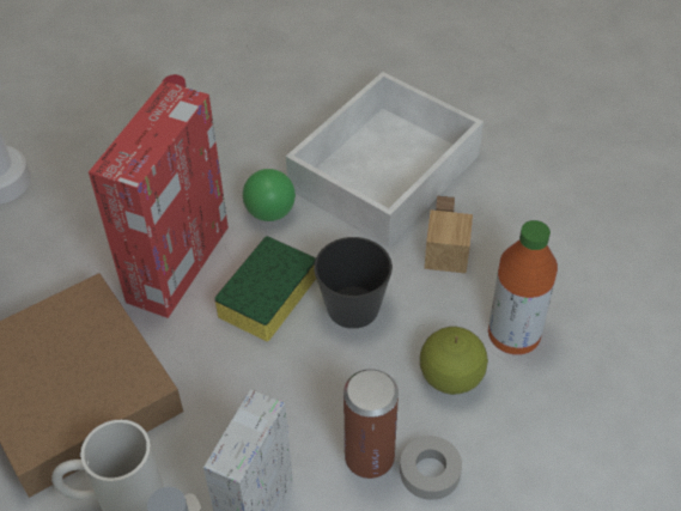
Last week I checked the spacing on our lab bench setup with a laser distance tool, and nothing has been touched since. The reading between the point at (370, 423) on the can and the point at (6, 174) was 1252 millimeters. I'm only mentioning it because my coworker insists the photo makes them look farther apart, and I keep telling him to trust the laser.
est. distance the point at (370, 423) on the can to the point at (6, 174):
1252 millimeters.
